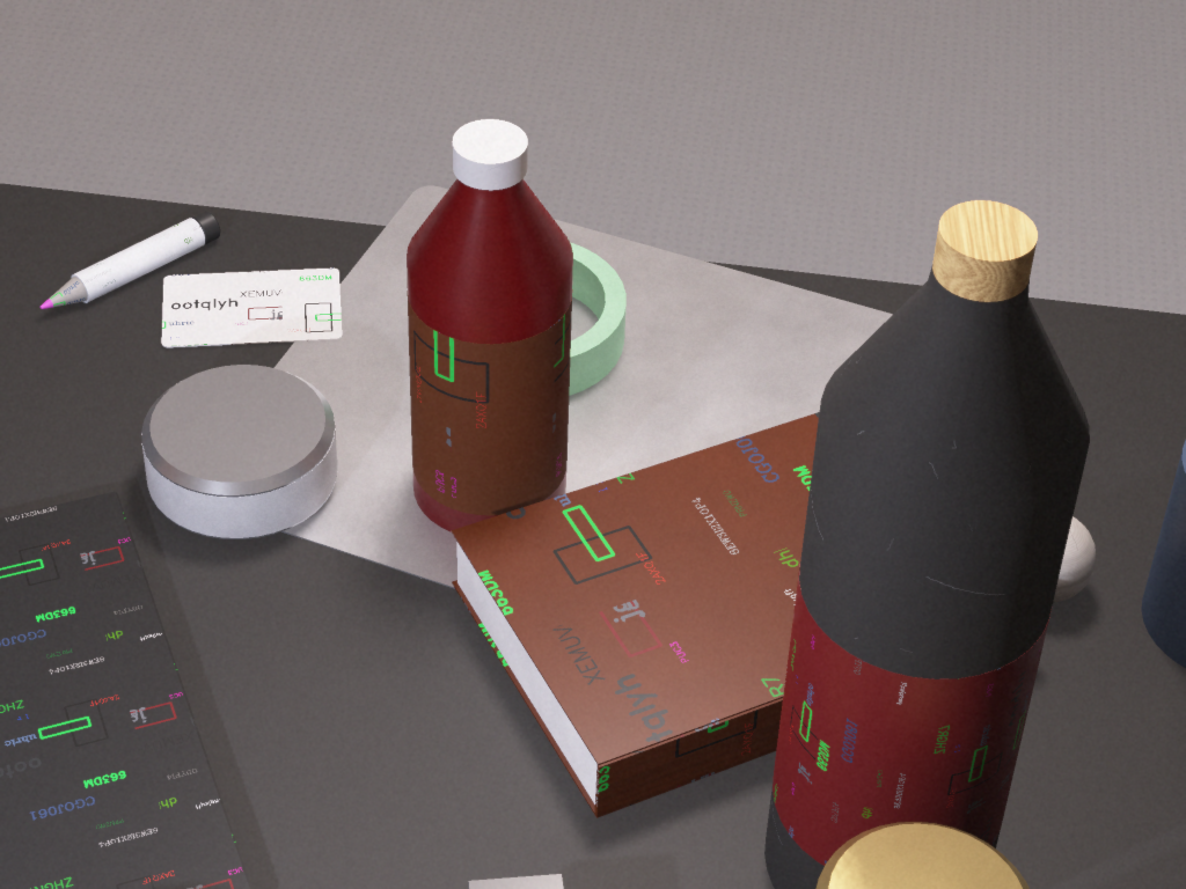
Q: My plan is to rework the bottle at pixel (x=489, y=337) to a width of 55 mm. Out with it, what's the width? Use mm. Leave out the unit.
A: 68
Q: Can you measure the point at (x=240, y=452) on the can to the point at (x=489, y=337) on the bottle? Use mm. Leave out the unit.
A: 137
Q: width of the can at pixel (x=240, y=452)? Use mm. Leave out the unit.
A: 83
